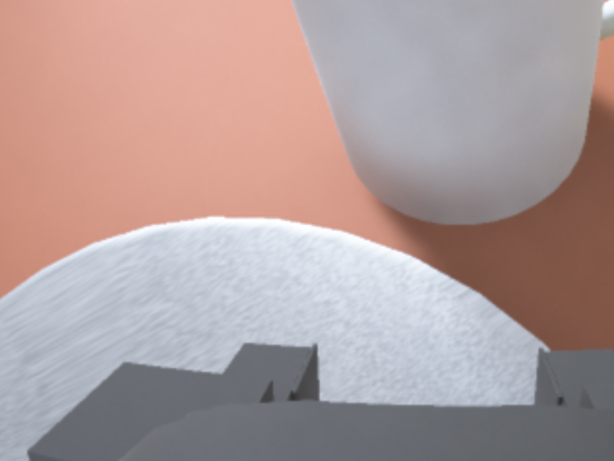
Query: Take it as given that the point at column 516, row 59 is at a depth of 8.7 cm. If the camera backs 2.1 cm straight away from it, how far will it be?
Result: 10.8 cm
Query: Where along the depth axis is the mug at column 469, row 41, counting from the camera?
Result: 8.3 cm
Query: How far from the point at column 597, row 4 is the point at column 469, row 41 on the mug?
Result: 2.6 cm
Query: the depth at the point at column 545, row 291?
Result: 11.9 cm
